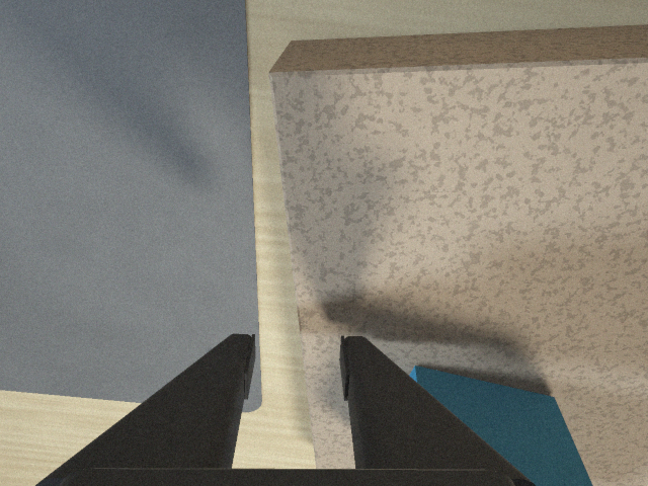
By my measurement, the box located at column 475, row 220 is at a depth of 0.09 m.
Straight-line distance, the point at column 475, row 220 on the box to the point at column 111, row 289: 0.13 m.
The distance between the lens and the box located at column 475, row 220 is 0.09 m.
